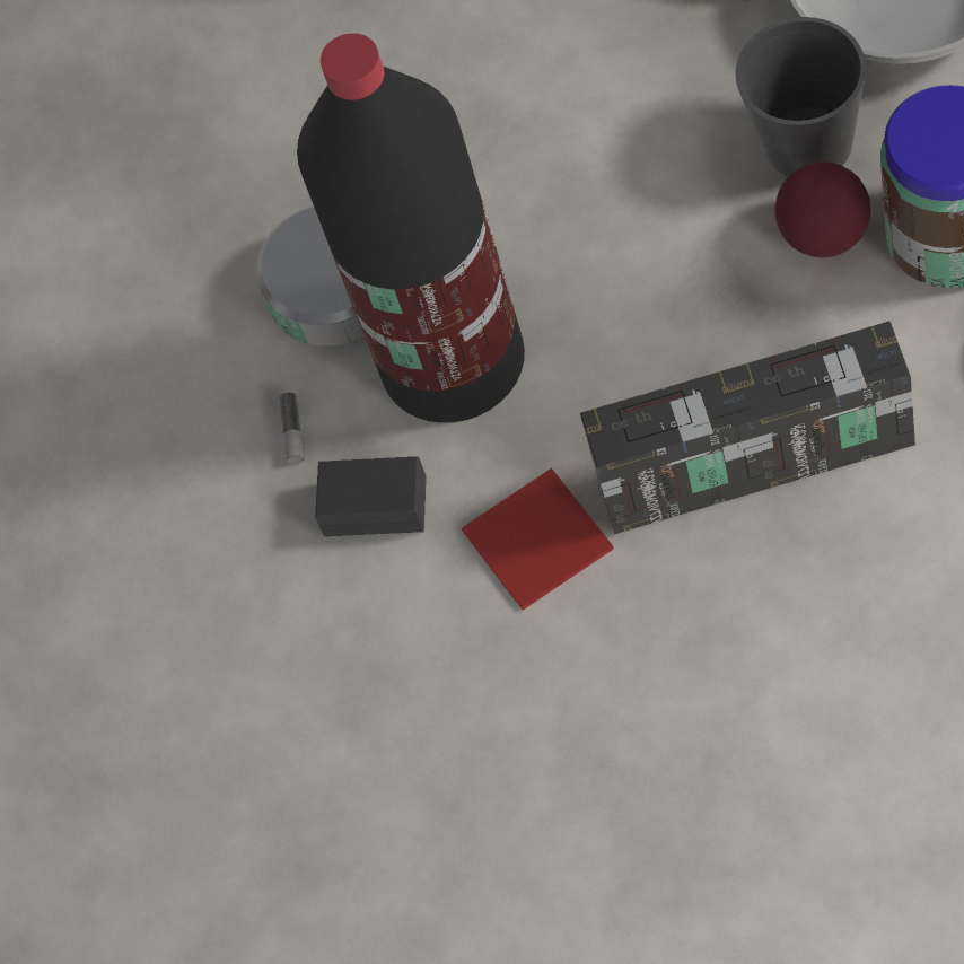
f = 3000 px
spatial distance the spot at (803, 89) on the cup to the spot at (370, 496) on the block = 0.37 metres
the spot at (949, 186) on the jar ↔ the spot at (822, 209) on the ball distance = 0.1 metres
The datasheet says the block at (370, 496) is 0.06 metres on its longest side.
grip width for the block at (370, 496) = 0.04 metres
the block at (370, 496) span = 0.06 metres
